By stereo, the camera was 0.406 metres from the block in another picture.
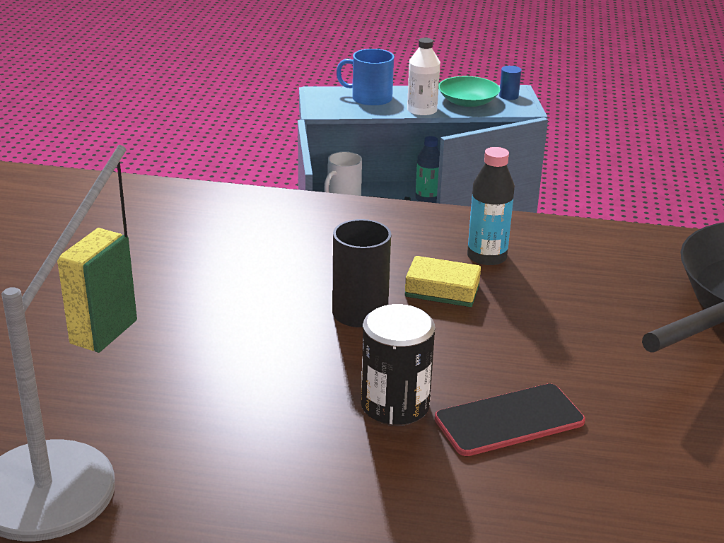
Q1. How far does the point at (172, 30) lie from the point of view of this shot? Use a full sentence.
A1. The point at (172, 30) is at a depth of 4.912 metres.

